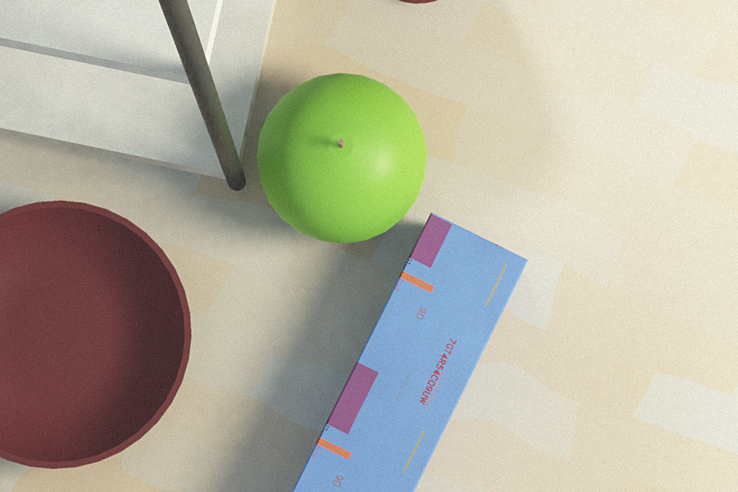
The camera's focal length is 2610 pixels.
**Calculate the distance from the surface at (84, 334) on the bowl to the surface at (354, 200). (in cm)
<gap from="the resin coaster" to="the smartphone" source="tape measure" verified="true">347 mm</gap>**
Looks like 14.3cm.

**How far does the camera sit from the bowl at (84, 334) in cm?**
Around 116.5cm.

